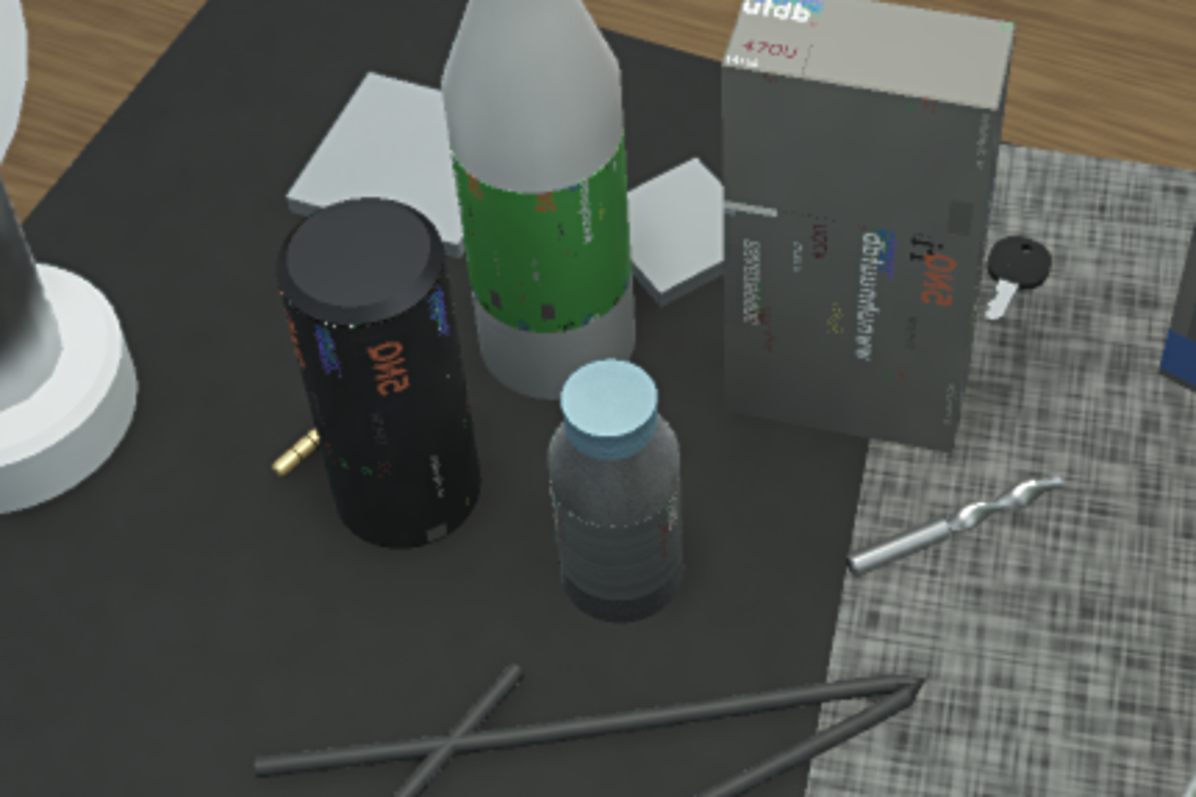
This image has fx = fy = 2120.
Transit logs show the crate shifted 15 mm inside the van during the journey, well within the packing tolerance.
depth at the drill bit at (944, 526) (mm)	747
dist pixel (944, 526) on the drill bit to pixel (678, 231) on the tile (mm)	169
